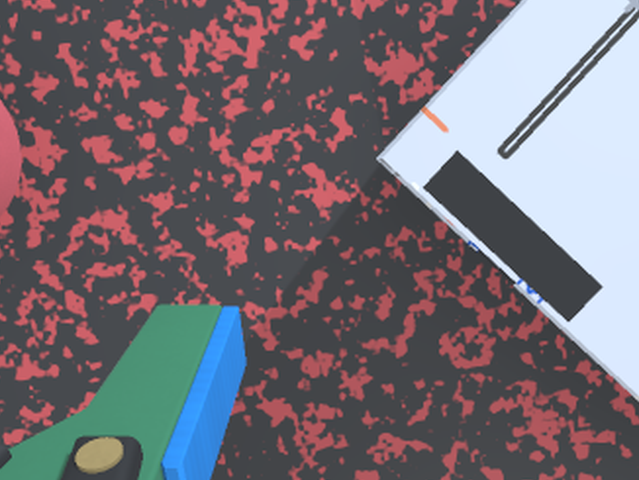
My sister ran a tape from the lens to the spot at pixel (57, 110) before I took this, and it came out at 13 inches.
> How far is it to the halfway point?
6.5 inches
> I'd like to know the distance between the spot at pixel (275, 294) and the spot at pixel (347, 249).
1.4 inches
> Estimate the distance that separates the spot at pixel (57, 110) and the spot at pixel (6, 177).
1.3 inches
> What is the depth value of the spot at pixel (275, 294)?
13 inches
